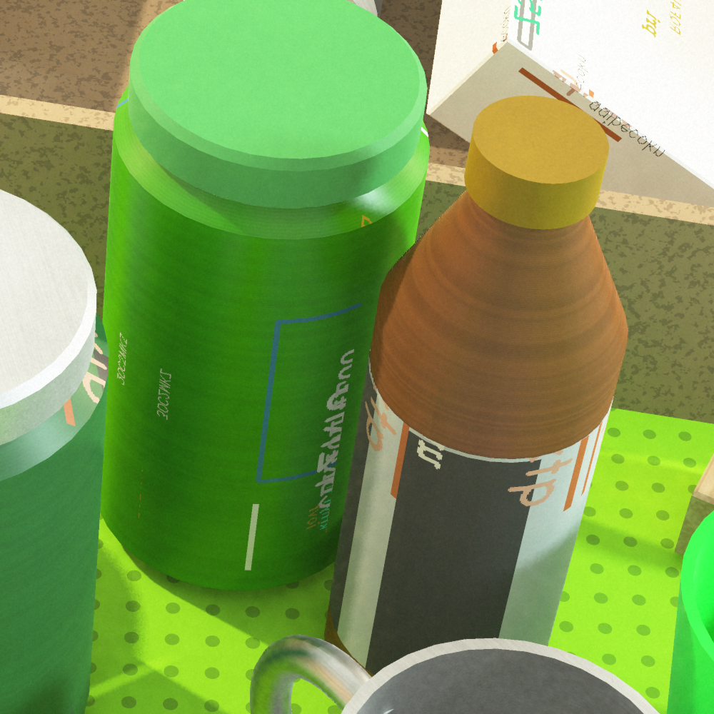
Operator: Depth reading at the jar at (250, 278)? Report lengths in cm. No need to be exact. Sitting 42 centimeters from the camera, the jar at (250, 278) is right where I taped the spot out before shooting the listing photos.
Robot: 42 centimeters
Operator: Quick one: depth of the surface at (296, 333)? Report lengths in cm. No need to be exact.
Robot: 43 centimeters
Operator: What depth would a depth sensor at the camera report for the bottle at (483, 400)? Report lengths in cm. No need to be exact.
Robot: 40 centimeters
